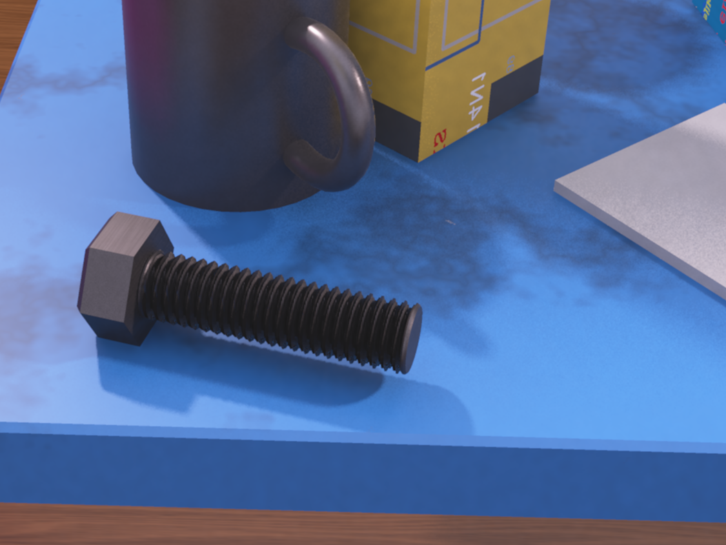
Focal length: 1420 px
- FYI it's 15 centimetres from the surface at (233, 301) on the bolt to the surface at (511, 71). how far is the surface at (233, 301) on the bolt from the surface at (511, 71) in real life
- The stated value is 15 centimetres.
